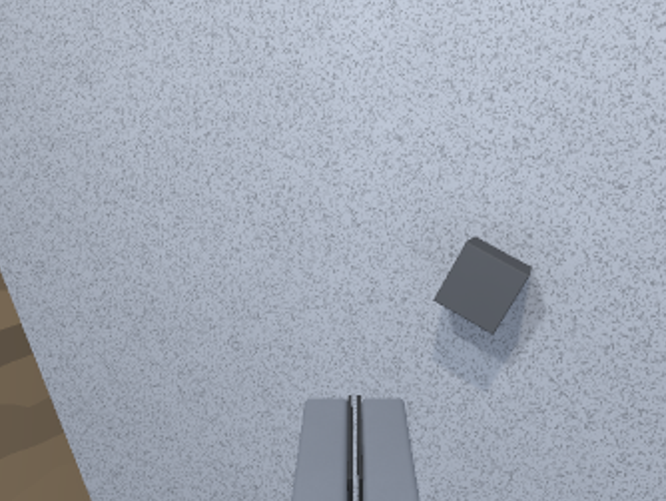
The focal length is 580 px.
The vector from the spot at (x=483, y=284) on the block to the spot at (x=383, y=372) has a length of 4.3 in.
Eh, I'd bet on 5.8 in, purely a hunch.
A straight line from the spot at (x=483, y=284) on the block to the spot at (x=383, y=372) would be 4.3 in long.
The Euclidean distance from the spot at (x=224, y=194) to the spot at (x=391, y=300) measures 5.8 in.
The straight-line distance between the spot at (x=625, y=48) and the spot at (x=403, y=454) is 11.9 in.
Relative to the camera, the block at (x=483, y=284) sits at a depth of 13 in.
